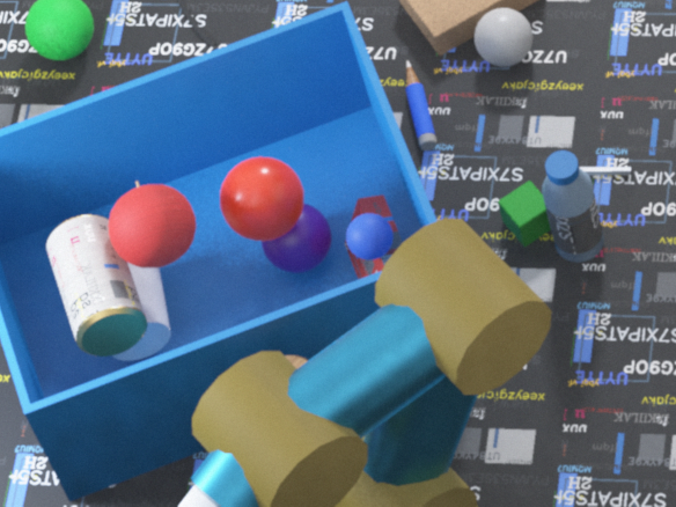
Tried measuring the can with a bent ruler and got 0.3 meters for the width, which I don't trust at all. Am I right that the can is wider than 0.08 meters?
No
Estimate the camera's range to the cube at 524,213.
Relative to the camera, the cube at 524,213 sits at a depth of 3.49 meters.
